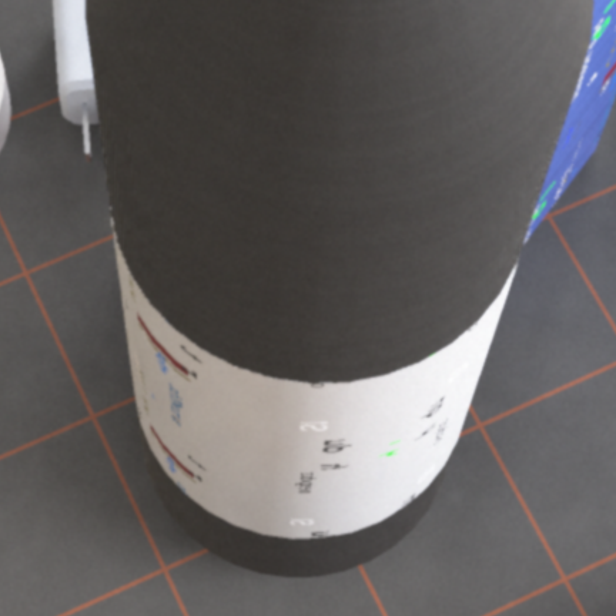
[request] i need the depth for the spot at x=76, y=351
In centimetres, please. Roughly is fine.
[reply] About 56 cm
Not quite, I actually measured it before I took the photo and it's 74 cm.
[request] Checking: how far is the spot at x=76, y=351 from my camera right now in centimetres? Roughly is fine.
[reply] 74 cm
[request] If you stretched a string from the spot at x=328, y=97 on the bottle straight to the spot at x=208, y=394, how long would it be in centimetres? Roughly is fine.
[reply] About 17 cm
